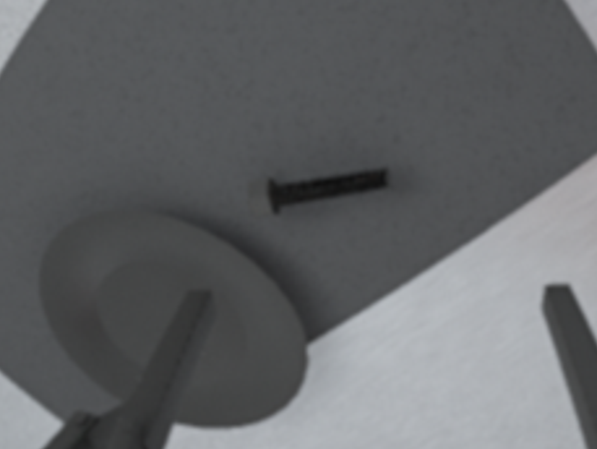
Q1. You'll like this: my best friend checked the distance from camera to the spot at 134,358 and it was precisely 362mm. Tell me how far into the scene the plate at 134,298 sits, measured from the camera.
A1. 330mm

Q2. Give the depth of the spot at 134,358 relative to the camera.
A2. 362mm

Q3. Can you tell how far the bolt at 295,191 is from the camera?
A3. 259mm

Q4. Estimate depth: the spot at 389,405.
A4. 357mm

